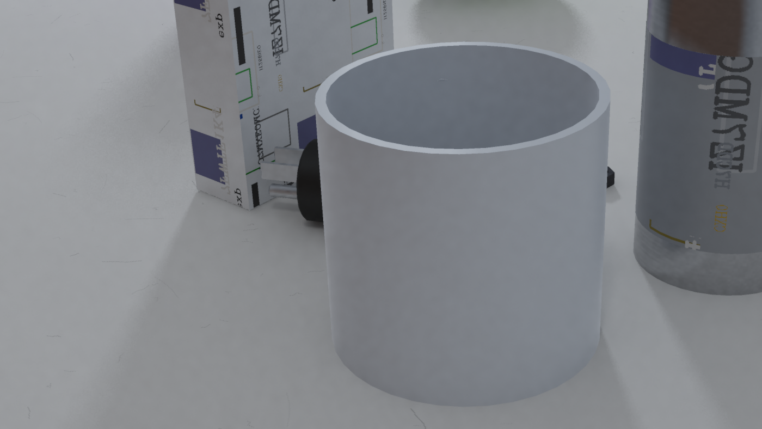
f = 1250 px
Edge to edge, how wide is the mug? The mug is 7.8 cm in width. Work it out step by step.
Real size ~ 7.8 cm, as given
So the width is 7.8 cm.
